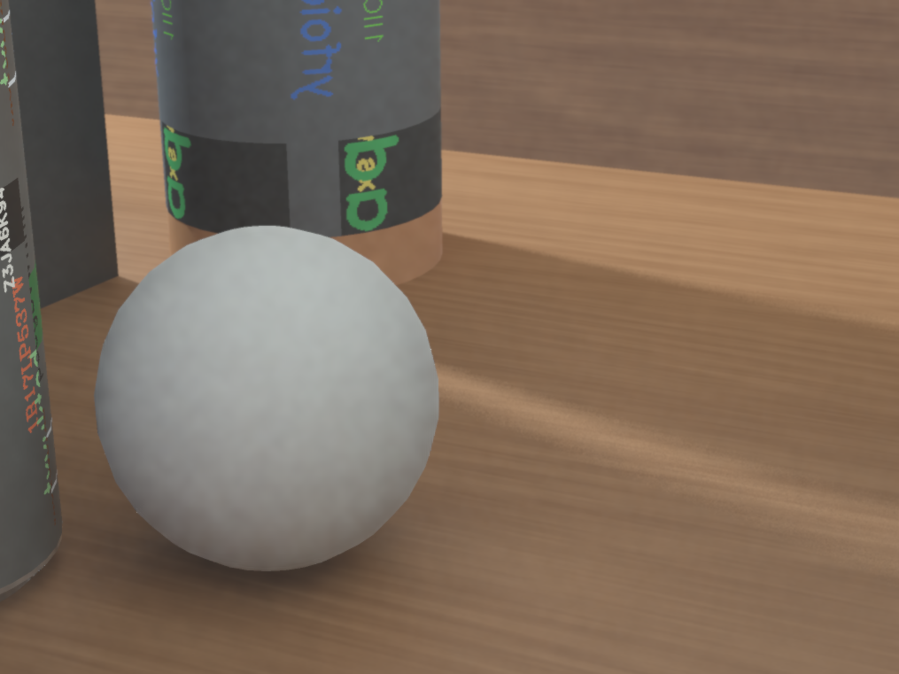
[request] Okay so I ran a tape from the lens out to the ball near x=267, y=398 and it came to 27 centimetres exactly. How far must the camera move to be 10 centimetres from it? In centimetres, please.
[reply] 17 centimetres
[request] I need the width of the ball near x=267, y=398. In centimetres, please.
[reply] 5.5 centimetres
